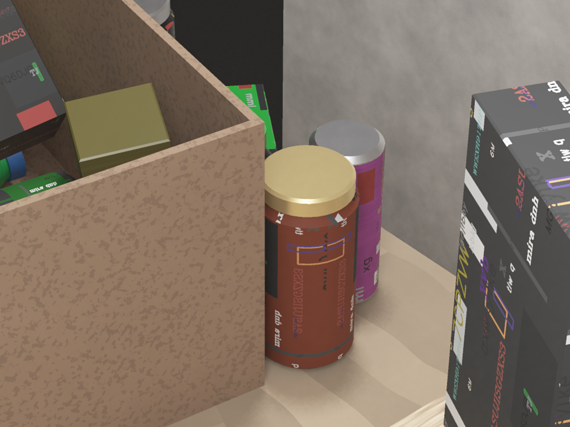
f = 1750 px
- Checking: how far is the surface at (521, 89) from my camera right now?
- 64.3 cm
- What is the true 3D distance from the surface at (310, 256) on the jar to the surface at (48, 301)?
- 18.8 cm
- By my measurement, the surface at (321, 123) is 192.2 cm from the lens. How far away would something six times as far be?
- 1153.2 cm
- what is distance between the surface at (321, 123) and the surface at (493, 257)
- 127.9 cm
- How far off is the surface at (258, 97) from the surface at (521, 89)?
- 73.5 cm
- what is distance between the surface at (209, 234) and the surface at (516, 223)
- 49.9 cm
